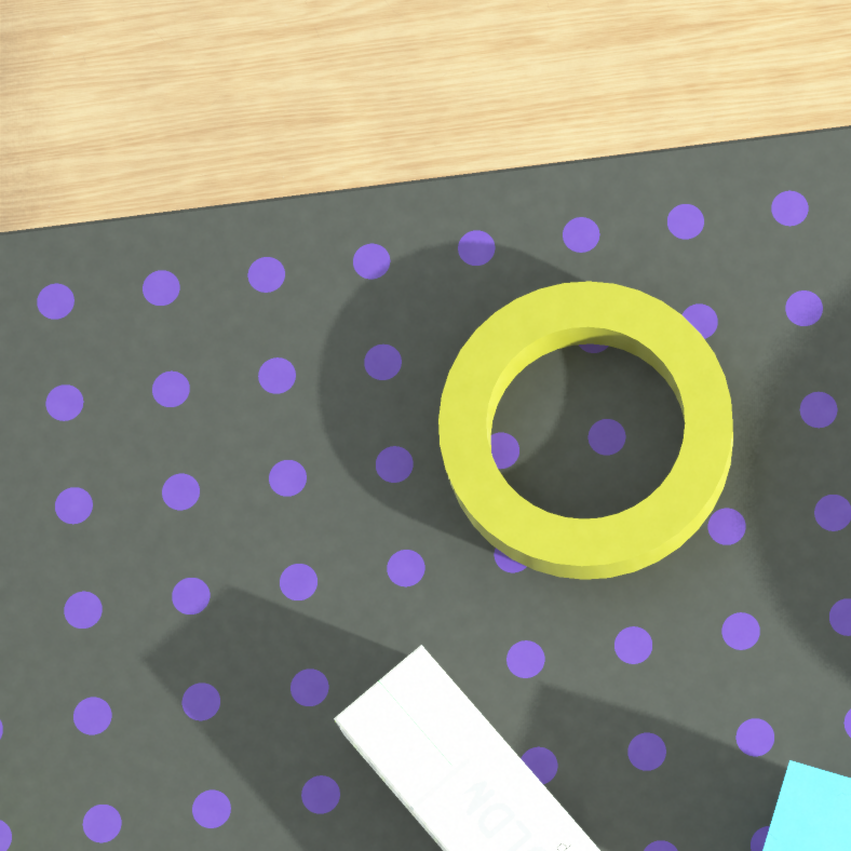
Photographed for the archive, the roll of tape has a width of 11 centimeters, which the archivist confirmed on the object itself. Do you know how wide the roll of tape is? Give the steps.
Actual span = 11.0 cm (from the question)
So the width is 11.0 cm.
